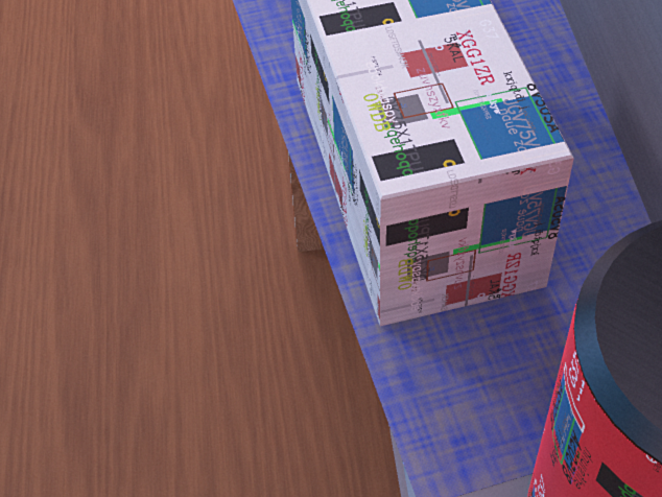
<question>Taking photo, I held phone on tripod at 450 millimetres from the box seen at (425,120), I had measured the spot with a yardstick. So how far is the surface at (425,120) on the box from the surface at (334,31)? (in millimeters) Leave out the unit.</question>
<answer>67</answer>
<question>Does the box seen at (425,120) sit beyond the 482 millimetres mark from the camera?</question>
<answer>No.</answer>
